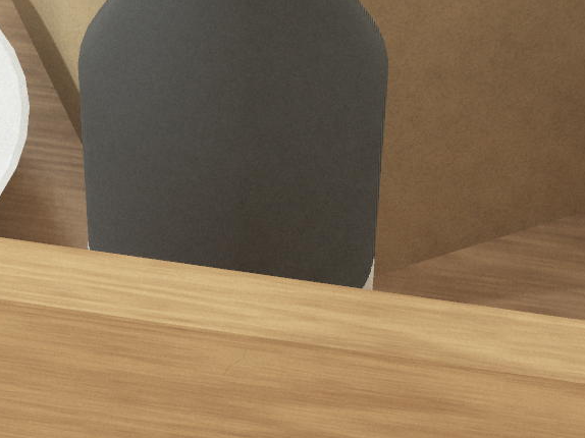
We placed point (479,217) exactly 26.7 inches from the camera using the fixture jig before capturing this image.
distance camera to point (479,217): 26.7 inches
